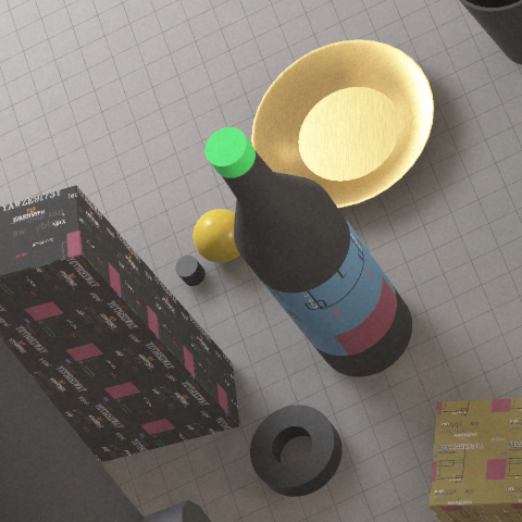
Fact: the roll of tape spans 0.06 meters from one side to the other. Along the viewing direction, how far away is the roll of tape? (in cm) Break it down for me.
Actual size = 6.0 cm, as given
Edges: (264, 482), (327, 420)
Size in the image = √((327 - 264)² + (482 - 420)²) = 88 px
Focal length ≈ 2700 px
Depth = focal length × actual size / size in the image = 2700 × 6.0 / 88 = 184.1 cm
